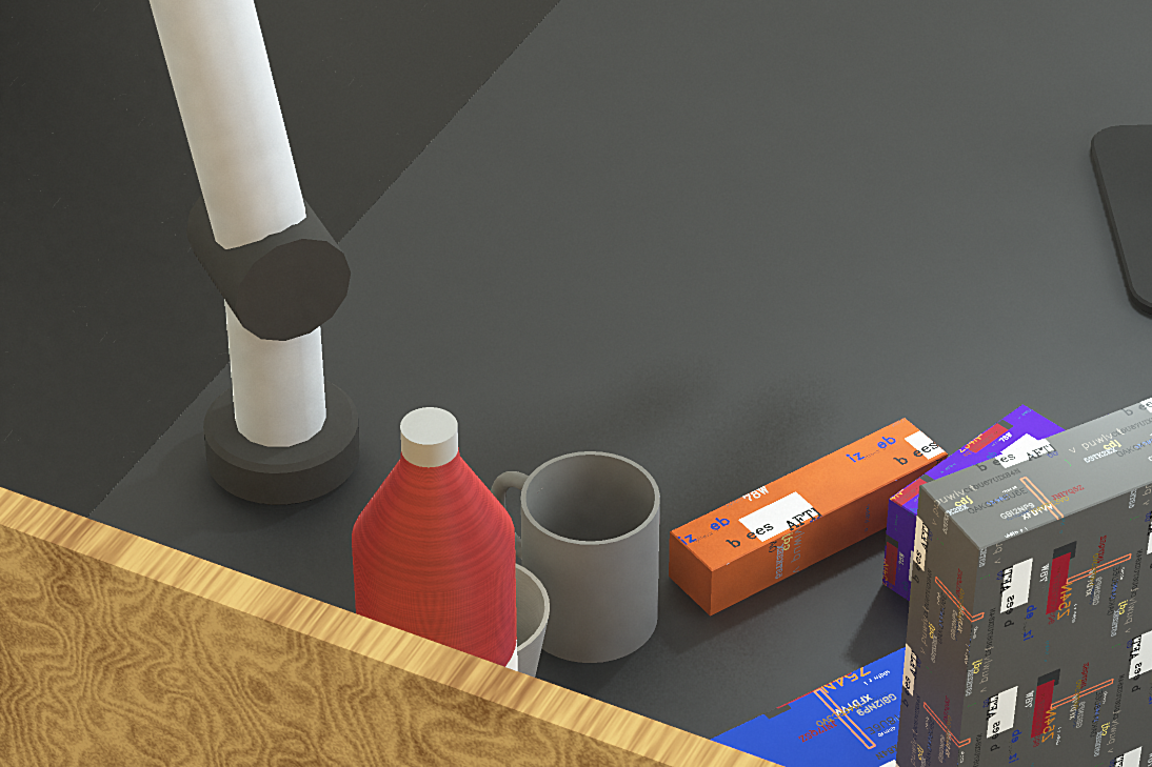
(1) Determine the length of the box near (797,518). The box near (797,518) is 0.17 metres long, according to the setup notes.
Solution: 0.17 metres.
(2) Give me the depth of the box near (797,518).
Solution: 1.8 metres.
